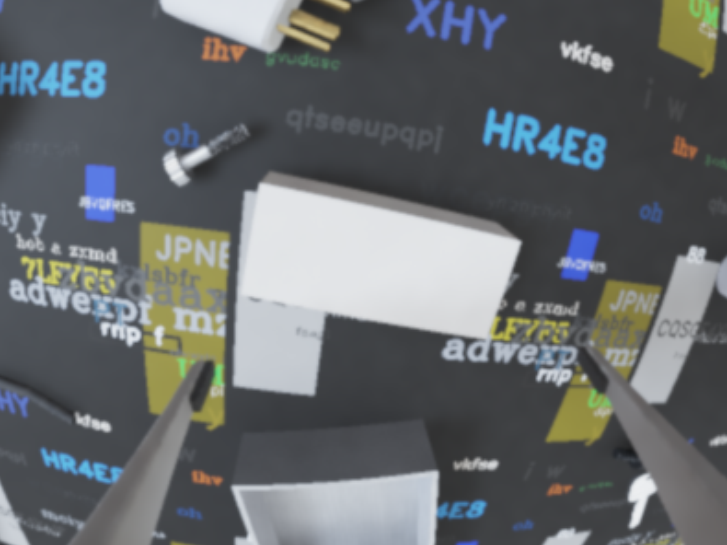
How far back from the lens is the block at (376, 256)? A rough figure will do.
approximately 14 cm

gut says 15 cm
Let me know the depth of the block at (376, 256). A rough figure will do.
approximately 14 cm

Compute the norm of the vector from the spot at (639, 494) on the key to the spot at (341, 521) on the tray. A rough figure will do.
approximately 18 cm

